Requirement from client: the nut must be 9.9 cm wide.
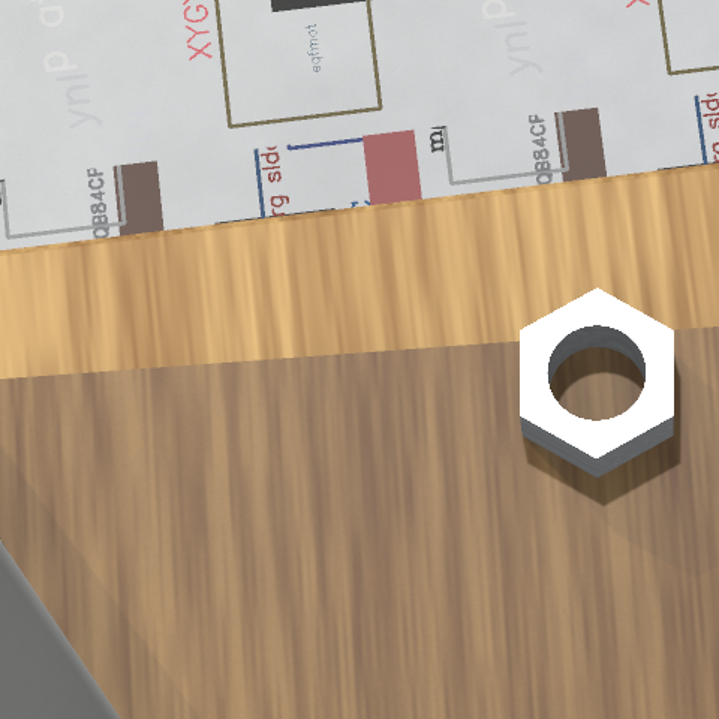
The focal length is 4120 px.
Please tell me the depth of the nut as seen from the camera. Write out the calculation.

True size: about 3.2 cm
Edges: (520, 382), (673, 382)
Apparent size = 673 - 520 = 153 px
Depth = focal length * true size / apparent size = 4120 * 3.2 / 153 = 86.2 cm
